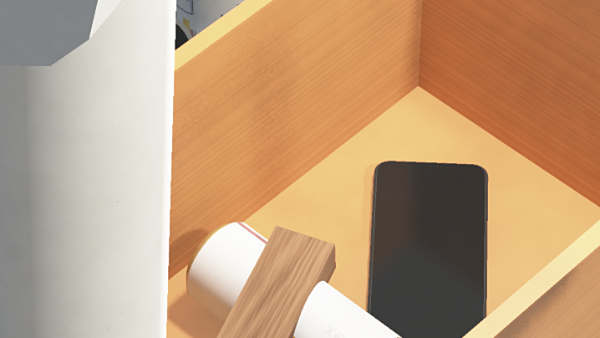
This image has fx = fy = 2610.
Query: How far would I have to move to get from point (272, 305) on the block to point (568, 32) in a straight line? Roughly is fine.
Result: 9 in
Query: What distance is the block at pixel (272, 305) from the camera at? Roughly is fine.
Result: 58 in
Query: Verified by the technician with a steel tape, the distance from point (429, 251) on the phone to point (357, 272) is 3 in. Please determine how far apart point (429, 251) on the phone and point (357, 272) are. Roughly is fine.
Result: 3 in
